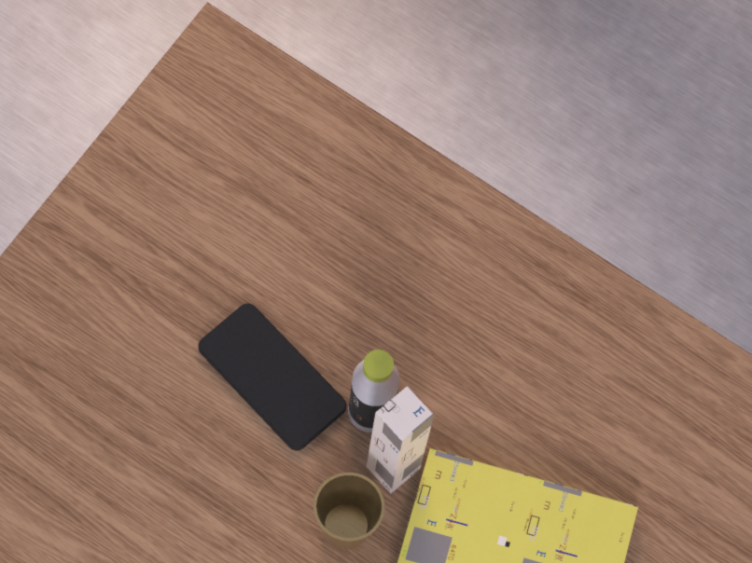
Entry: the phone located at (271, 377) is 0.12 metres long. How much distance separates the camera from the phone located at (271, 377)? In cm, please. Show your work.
True span ≈ 12.0 cm, as given
Opposite edges: (221, 322), (323, 430)
Apparent span = sqrt((323 - 221)^2 + (430 - 322)^2) = 149 px
Focal length ≈ 2110 px
Distance = focal length * true span / apparent span = 2110 * 12.0 / 149 = 169.9 cm
